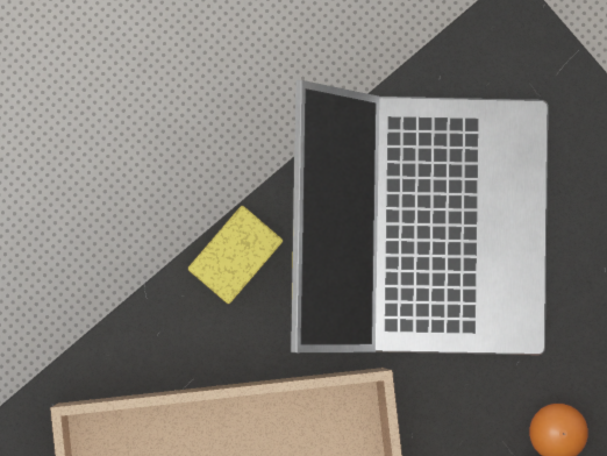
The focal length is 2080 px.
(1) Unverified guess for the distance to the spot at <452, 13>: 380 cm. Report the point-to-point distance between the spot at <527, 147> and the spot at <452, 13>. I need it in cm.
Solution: 72 cm
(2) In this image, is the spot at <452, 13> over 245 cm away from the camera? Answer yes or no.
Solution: Yes
